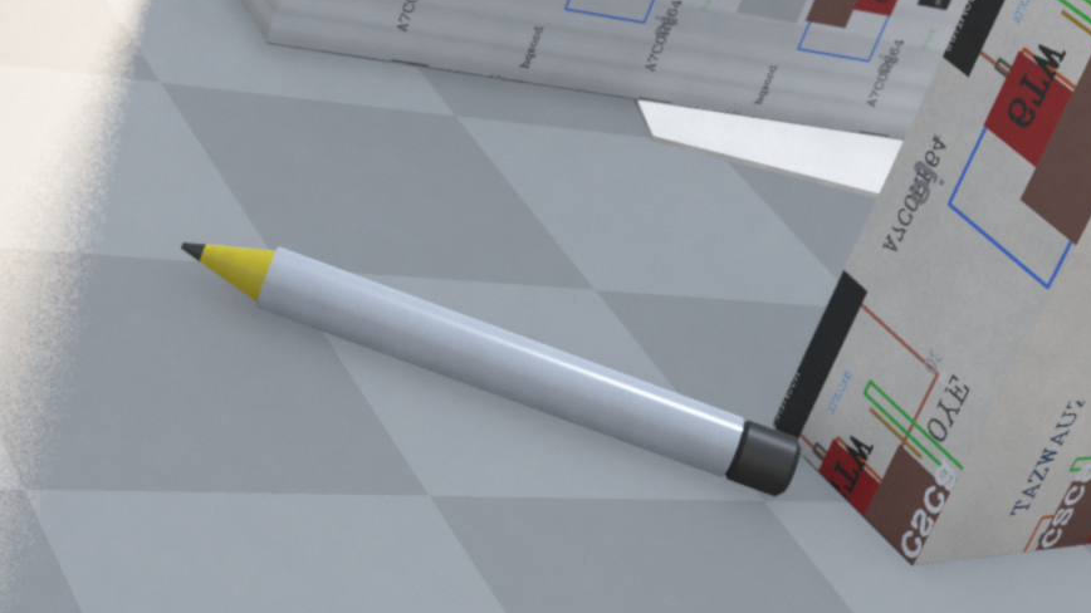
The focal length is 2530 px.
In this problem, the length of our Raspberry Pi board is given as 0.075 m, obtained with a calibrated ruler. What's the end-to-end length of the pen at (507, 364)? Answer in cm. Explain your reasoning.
Depth ≈ 36.6 cm
Edge pixels: (181, 245), (795, 471)
Apparent size = sqrt((795 - 181)^2 + (471 - 245)^2) = 654 px
Real size = depth * apparent size / focal length = 36.6 * 654 / 2530 = 9.5 cm
